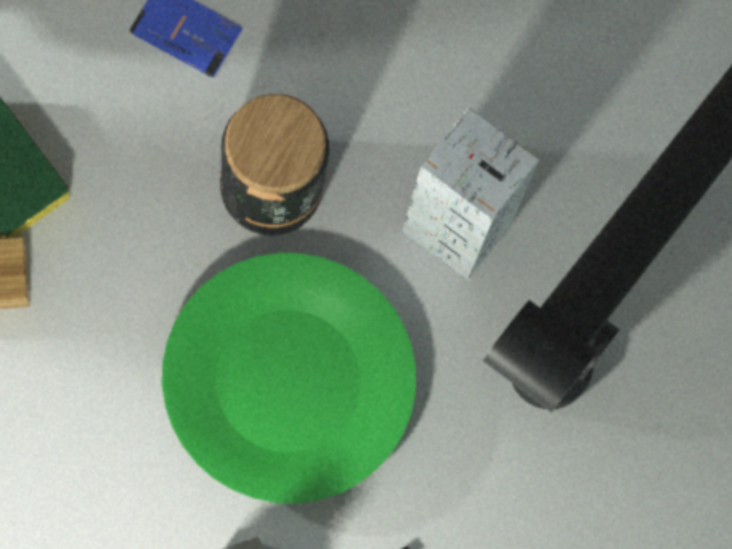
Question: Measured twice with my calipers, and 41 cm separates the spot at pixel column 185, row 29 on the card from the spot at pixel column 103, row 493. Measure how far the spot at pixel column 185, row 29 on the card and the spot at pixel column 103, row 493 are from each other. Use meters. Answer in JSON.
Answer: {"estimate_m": 0.41}

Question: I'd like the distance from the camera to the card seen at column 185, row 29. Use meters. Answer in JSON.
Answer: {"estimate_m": 2.44}

